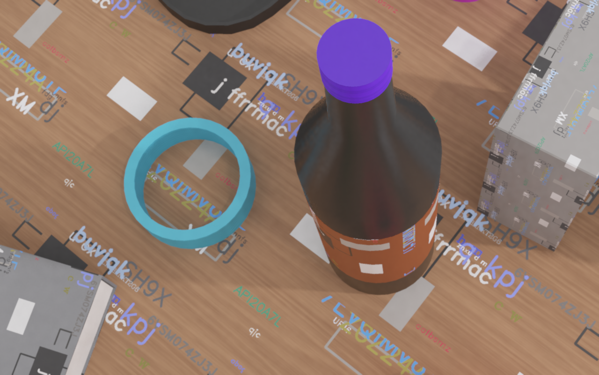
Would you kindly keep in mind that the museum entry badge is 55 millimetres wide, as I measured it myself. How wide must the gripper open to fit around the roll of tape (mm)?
94
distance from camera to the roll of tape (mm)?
690
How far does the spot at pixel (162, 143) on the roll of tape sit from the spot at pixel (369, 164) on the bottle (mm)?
282
